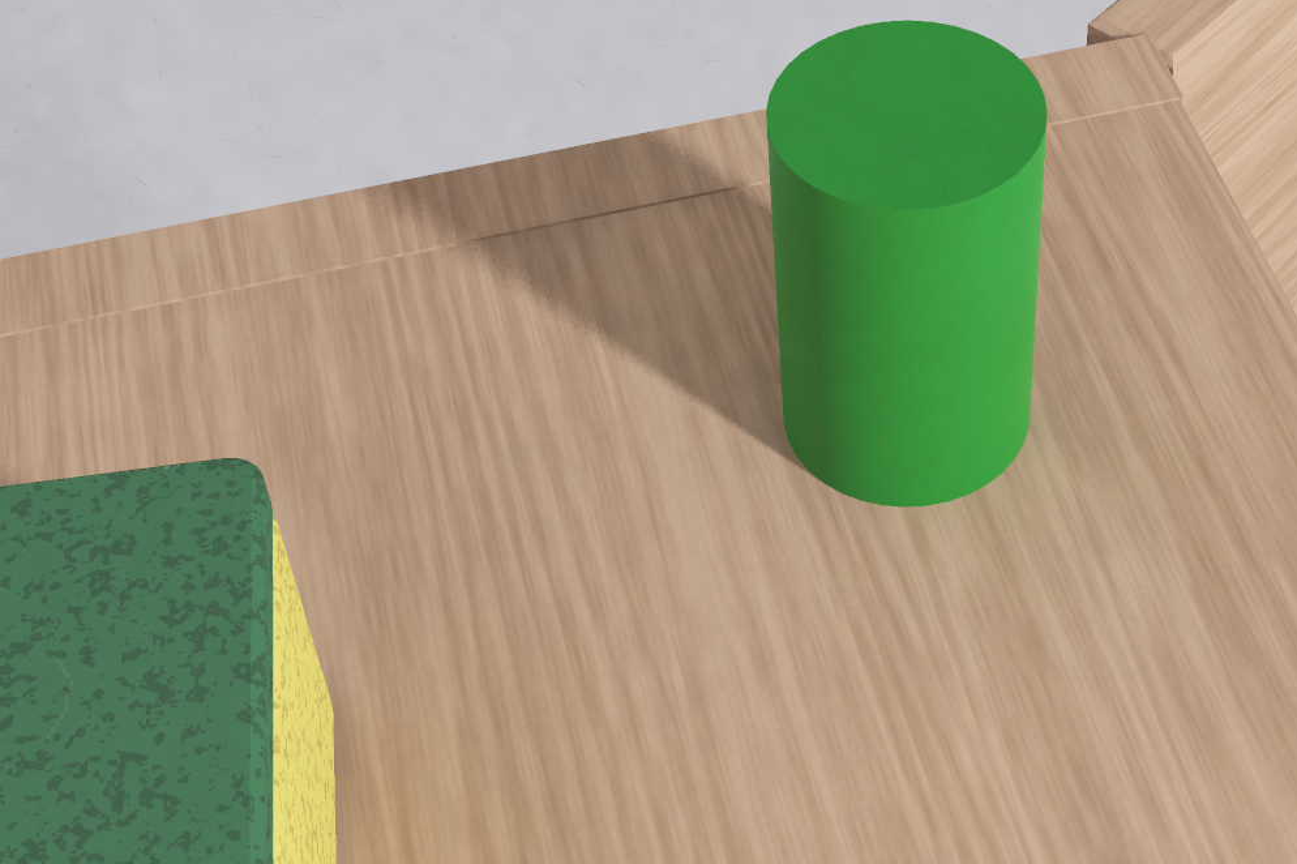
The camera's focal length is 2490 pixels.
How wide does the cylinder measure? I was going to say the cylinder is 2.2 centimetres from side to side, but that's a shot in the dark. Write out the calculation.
Distance from the camera ≈ 25.9 cm
Edge pixels: (775, 264), (1037, 264)
Size in pixels = 1037 - 775 = 262 px
Physical size = distance from the camera × size in pixels / focal length = 25.9 × 262 / 2490 = 2.7 cm
